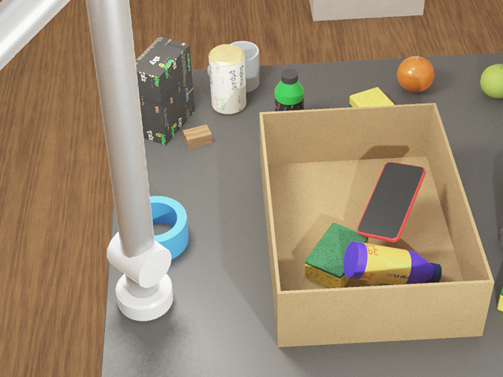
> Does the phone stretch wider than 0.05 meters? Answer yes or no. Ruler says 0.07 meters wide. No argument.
yes
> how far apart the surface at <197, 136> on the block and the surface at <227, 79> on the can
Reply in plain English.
It comes to 0.12 meters.
